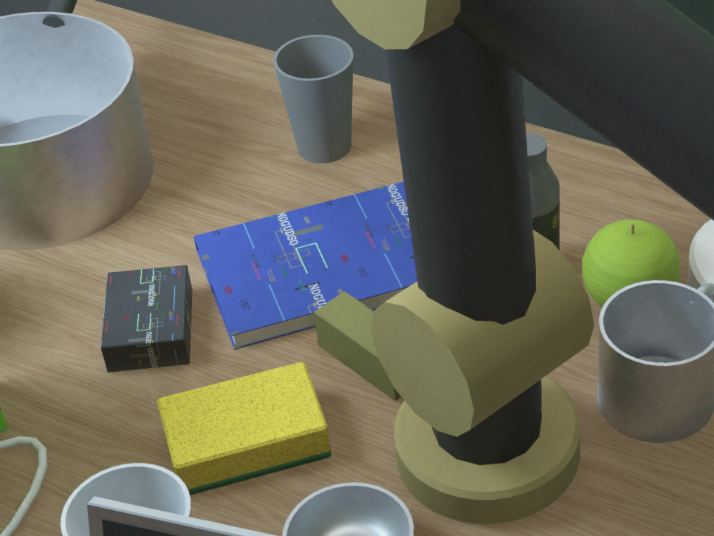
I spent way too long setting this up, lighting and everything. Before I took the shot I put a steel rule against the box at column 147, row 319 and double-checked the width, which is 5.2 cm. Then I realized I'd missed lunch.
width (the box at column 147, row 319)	5.2 cm.
